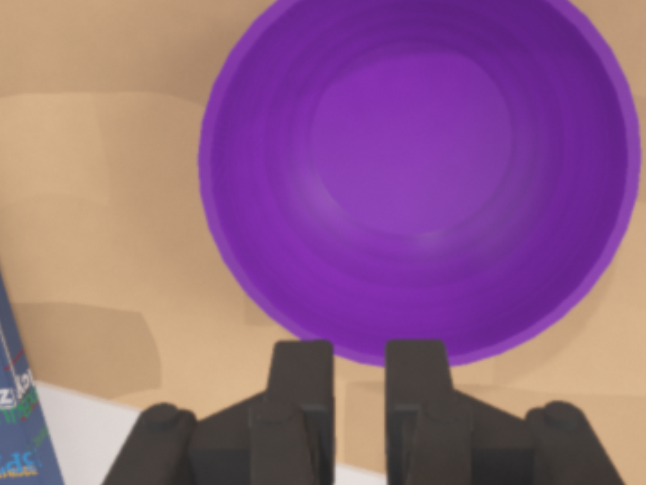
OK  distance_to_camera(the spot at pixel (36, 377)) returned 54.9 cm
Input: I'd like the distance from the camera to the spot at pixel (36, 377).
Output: 54.9 cm
